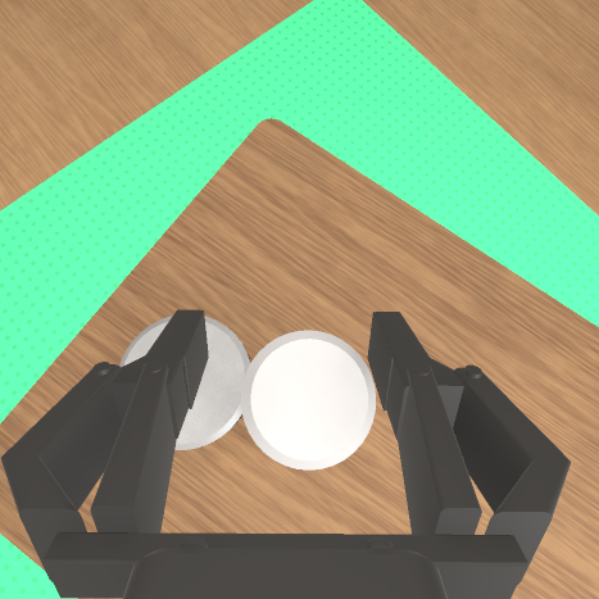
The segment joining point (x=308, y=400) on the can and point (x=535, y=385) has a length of 22.6 cm.
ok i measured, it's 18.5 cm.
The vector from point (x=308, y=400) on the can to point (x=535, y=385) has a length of 18.5 cm.
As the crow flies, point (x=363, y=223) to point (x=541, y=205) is 12.5 cm.
